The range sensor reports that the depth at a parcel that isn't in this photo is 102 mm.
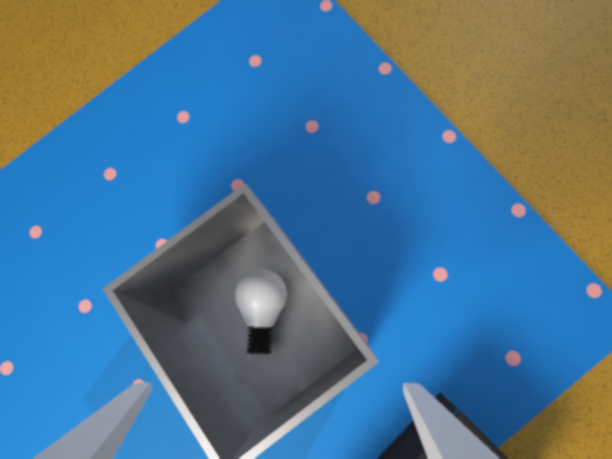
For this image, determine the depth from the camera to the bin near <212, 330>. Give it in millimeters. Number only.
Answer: 249
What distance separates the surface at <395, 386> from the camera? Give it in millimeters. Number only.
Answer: 239
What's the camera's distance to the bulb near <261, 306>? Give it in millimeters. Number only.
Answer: 223
